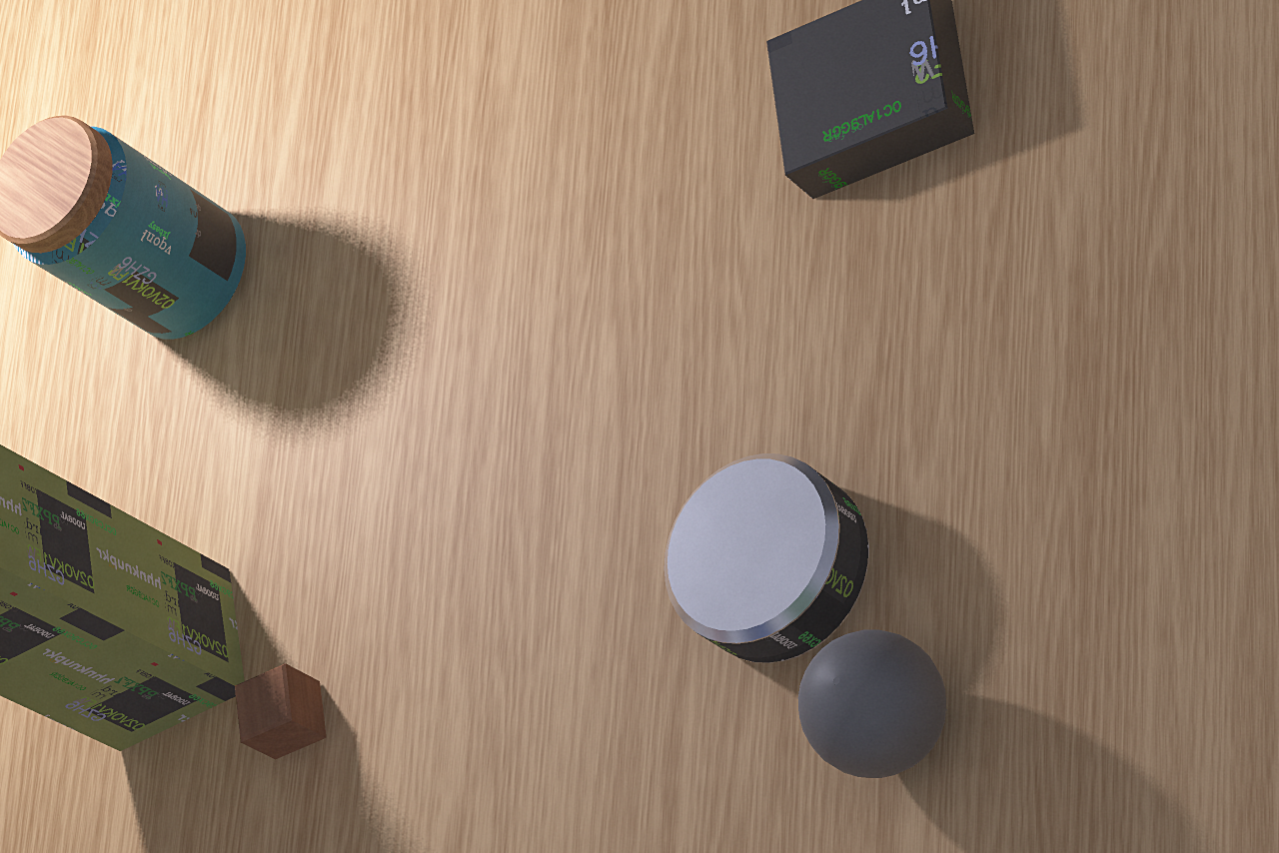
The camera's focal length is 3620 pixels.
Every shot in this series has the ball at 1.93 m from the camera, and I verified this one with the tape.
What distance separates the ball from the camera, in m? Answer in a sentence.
It's 1.93 m away.
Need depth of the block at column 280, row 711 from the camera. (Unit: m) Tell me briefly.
Depth: 2.2 m.
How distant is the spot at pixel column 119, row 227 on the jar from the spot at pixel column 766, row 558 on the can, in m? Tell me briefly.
0.52 m
